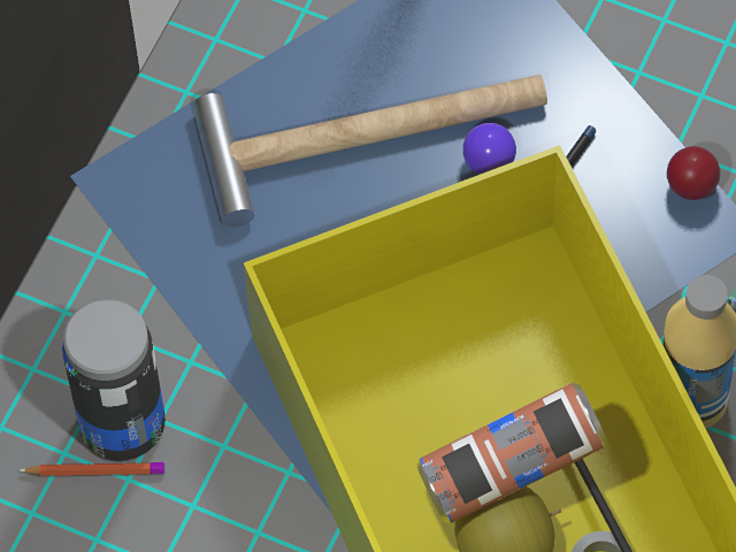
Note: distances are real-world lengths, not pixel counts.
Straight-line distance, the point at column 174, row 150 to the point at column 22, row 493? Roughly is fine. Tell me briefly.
0.3 meters
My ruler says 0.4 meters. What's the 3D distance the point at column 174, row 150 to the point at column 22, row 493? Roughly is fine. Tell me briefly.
It comes to 0.4 meters.
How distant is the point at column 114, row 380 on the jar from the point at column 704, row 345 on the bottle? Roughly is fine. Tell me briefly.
I get 0.5 meters.
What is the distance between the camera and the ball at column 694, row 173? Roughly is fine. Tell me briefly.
3.4 meters from the camera.
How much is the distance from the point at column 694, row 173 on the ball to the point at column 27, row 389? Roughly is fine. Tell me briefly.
0.7 meters
